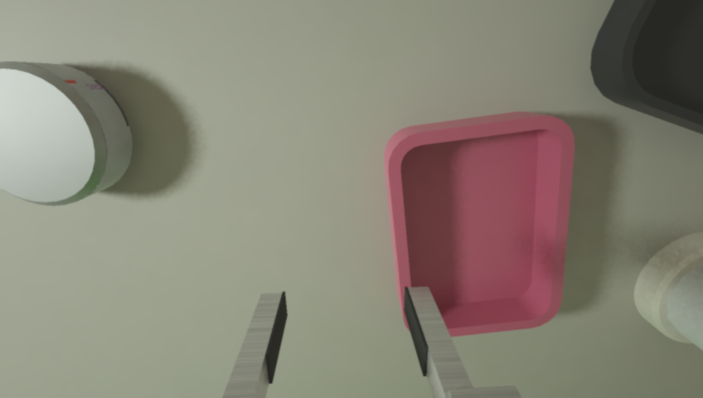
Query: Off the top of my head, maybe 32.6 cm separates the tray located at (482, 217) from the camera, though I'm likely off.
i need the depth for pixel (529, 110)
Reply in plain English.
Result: 22.6 cm or so.
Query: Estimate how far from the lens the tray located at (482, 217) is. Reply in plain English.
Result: Looks like 24.8 cm.
